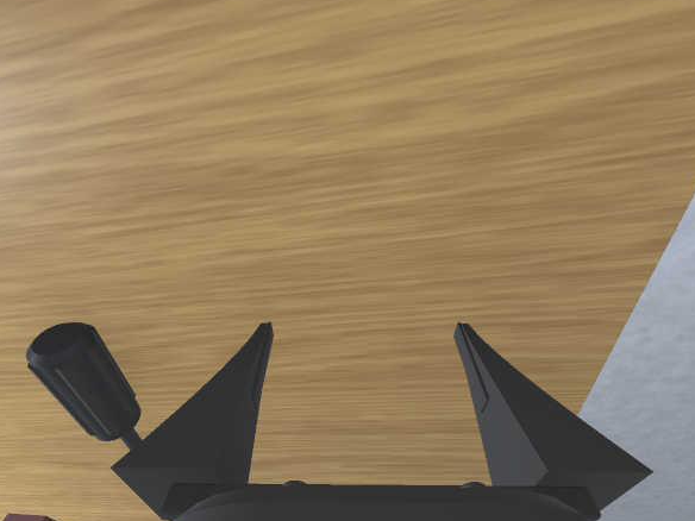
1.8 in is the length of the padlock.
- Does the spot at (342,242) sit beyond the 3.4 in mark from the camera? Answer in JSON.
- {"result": true}
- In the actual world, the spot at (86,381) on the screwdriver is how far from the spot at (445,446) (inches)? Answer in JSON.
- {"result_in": 7.6}
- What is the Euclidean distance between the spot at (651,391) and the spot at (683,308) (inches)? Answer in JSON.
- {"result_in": 18.7}
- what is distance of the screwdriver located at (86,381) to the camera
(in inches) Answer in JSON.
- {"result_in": 5.4}
